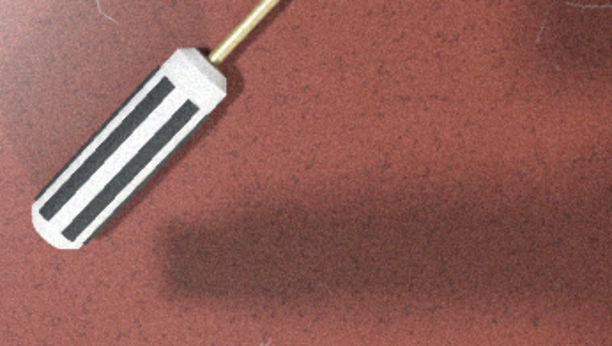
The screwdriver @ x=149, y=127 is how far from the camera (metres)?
The camera sees the screwdriver @ x=149, y=127 at a depth of 0.214 m.
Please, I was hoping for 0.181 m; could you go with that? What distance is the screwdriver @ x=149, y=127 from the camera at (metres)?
Along the camera's viewing axis, the screwdriver @ x=149, y=127 is 0.214 m out.
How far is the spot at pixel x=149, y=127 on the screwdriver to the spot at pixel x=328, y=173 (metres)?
Straight-line distance, the spot at pixel x=149, y=127 on the screwdriver to the spot at pixel x=328, y=173: 0.056 m.
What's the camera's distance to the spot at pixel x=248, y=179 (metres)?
The camera is separated from the spot at pixel x=248, y=179 by 0.241 m.
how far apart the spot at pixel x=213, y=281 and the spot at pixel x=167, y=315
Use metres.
As the crow flies, the spot at pixel x=213, y=281 to the spot at pixel x=167, y=315 is 0.017 m.
